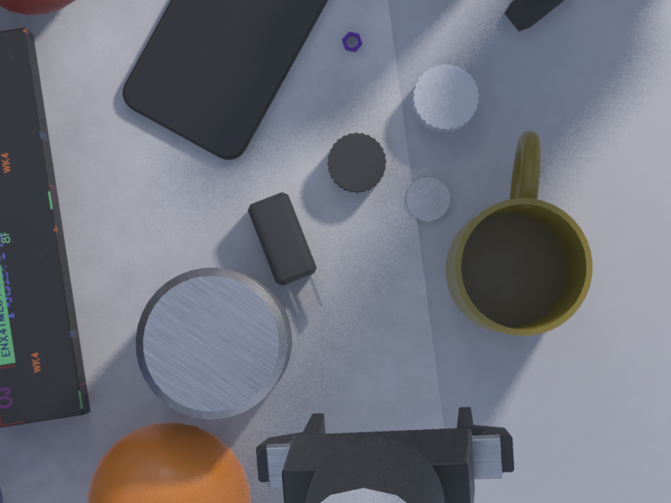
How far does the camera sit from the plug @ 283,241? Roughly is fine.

1.3 m

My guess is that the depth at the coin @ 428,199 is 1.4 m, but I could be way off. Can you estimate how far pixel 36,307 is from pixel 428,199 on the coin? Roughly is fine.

0.2 m

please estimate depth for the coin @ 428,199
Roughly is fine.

1.3 m

